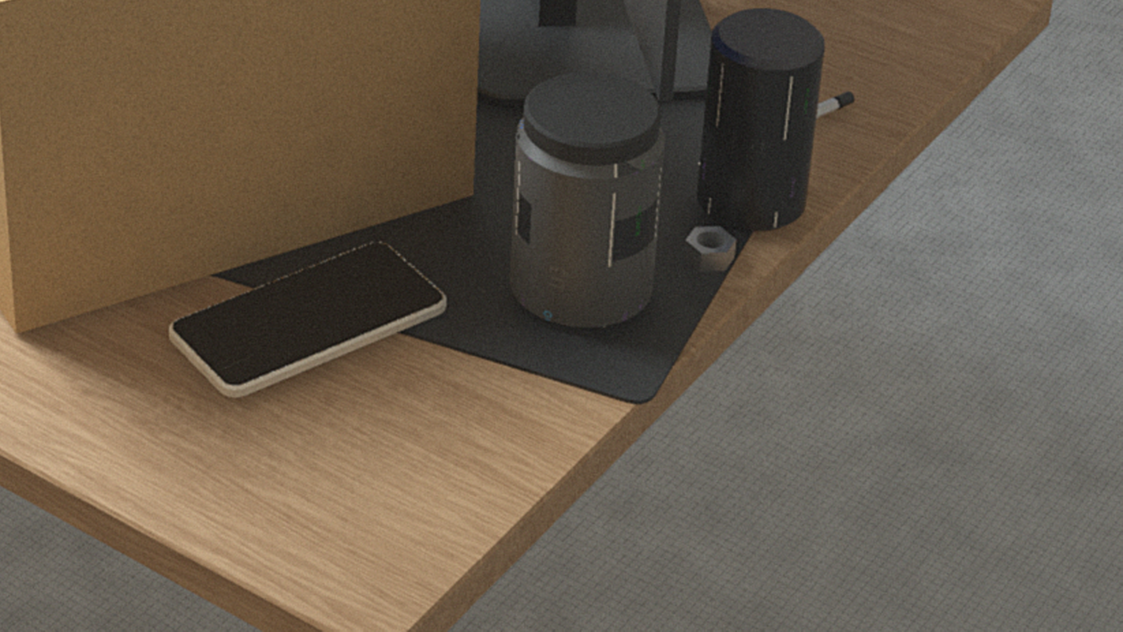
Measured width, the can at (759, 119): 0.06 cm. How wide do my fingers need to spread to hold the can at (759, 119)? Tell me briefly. 0.06 cm can't be right. It looks like about 0.06 metres.
